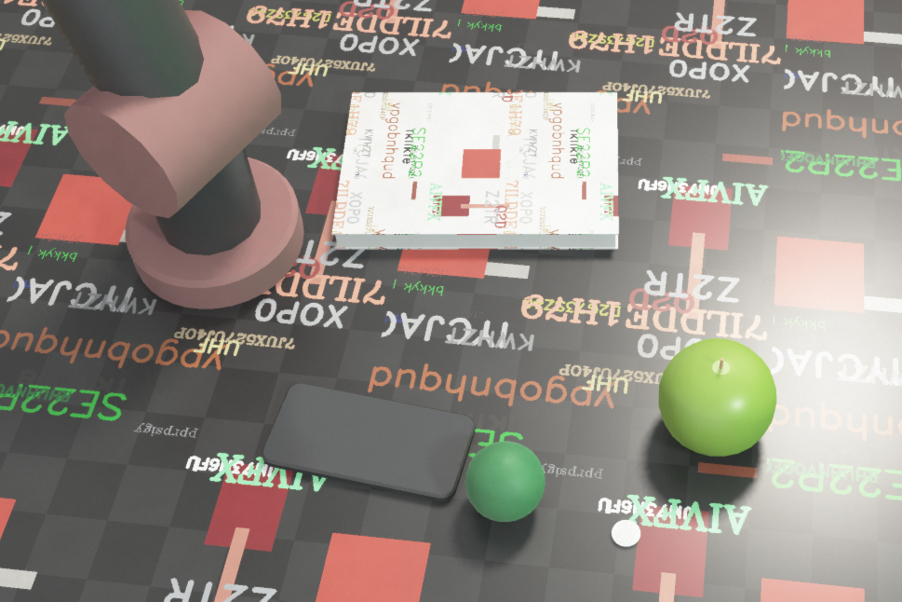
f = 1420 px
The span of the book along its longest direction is 0.224 m.
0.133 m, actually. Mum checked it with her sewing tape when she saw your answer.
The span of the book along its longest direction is 0.133 m.
